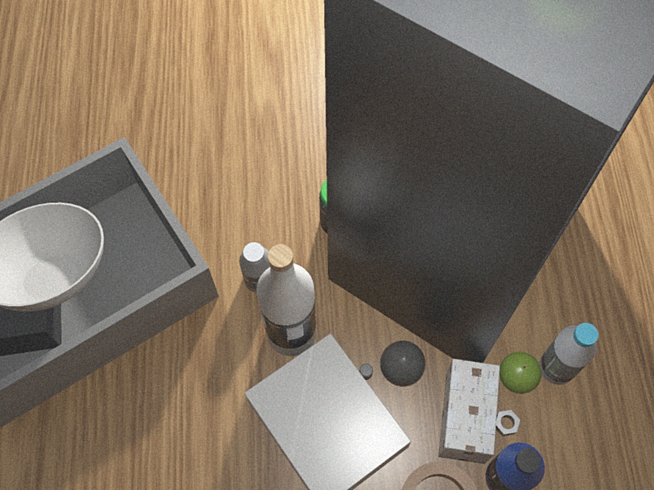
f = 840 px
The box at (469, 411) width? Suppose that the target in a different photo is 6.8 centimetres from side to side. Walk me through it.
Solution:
Depth ≈ 115.8 cm
Opposite edges: (442, 409), (496, 414)
Apparent size = √((496 − 442)² + (414 − 409)²) = 54 px
Physical size = depth × apparent size ÷ focal length = 115.8 × 54 ÷ 840 = 7.4 cm
